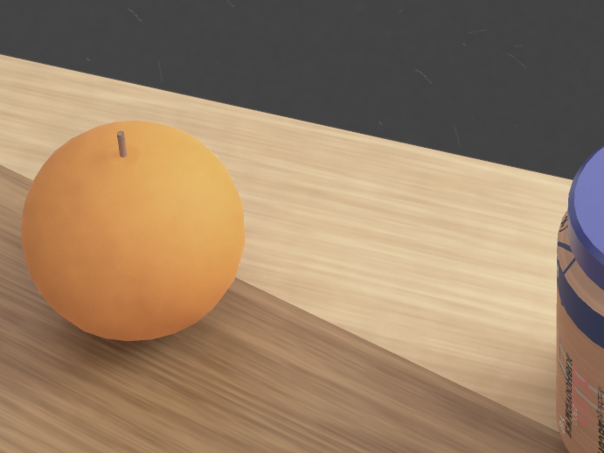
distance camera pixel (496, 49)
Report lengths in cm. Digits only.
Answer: 249
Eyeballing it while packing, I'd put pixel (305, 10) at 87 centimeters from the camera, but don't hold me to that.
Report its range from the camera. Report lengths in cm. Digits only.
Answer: 254
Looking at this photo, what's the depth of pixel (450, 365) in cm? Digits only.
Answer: 101
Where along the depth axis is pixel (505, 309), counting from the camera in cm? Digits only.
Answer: 103
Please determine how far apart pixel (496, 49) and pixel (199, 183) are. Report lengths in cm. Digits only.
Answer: 152
